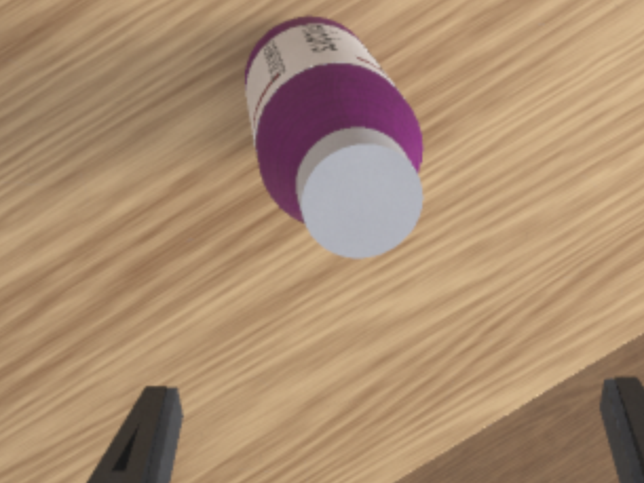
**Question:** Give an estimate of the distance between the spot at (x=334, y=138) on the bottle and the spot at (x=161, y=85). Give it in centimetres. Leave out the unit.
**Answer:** 12

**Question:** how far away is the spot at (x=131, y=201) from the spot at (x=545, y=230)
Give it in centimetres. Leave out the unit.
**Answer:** 16.2

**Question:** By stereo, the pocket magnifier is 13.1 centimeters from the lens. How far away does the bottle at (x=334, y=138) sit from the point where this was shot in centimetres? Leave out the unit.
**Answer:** 22.8

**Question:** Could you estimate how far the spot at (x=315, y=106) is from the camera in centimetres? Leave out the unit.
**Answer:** 24.2

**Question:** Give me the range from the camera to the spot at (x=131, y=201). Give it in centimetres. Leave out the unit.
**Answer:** 34.4

